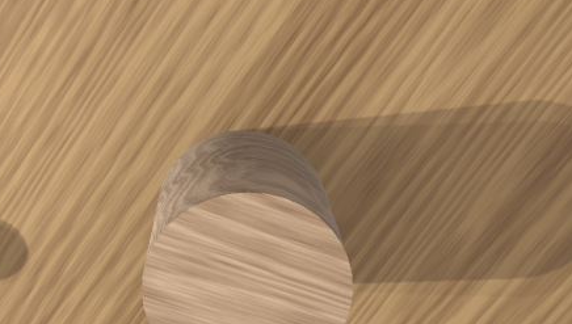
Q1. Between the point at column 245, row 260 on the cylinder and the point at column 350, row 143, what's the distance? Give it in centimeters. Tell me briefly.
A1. Just about 5.3 cm.

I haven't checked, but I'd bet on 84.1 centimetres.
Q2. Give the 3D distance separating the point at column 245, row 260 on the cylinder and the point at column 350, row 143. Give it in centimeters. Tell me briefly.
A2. Straight line: 5.3 cm.

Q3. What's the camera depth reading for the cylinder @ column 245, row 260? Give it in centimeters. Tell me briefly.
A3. Depth: 16.1 cm.

